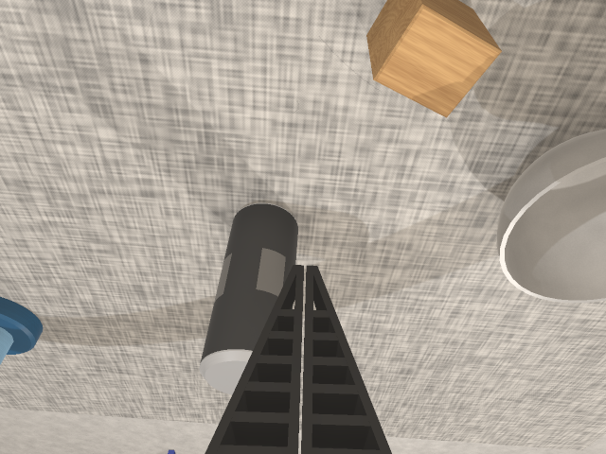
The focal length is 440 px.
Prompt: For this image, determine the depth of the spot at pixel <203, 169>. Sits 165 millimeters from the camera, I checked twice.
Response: 165 millimeters

